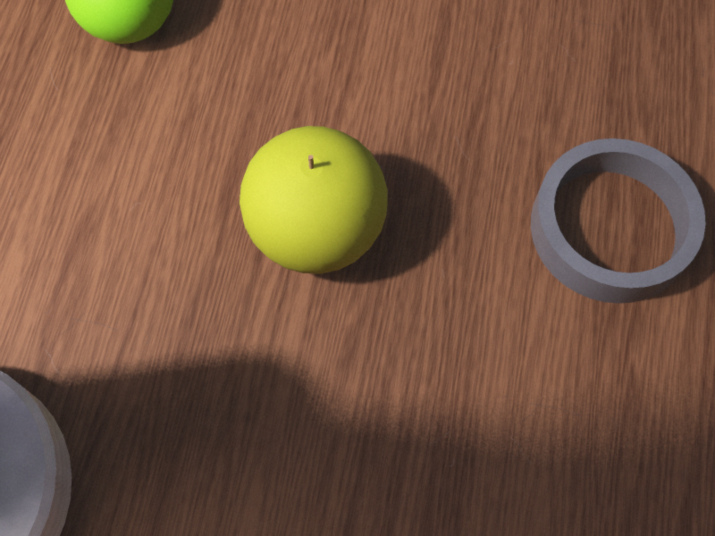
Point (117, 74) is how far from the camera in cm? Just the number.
56.8
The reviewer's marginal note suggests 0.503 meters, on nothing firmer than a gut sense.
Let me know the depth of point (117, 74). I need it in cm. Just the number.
56.8
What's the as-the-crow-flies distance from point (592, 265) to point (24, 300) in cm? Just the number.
31.7
